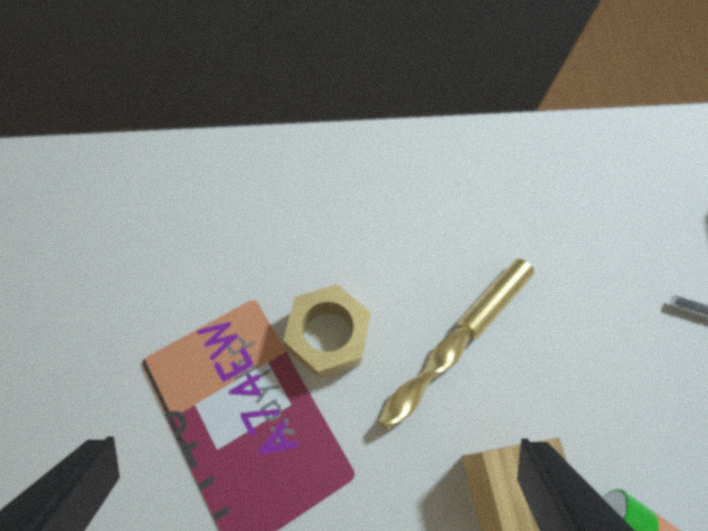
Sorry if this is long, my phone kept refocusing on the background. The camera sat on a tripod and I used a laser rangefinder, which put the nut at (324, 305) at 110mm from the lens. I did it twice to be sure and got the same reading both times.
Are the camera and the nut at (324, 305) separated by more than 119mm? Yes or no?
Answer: No
